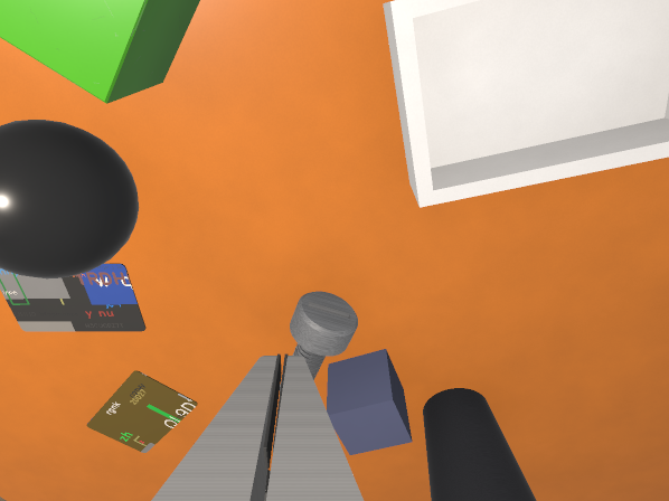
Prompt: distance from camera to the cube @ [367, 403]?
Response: approx. 9.7 inches

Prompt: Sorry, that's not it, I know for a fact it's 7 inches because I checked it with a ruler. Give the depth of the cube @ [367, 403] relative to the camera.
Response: 7 inches

